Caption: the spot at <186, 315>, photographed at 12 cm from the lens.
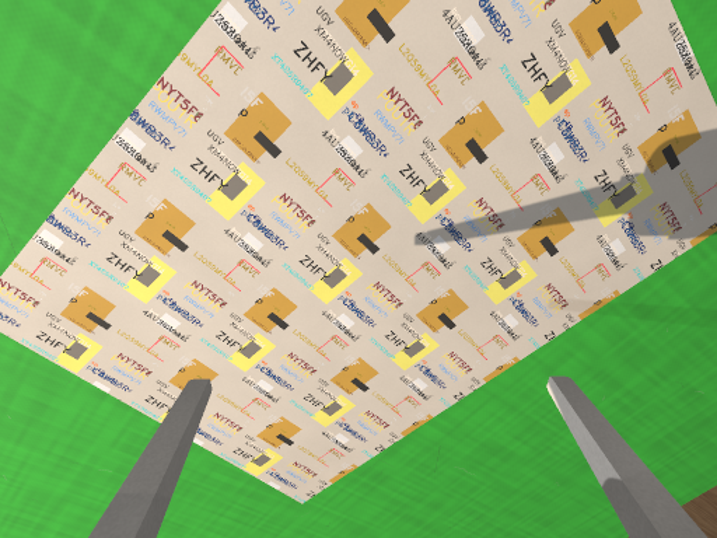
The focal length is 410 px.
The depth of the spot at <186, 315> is 12 cm.
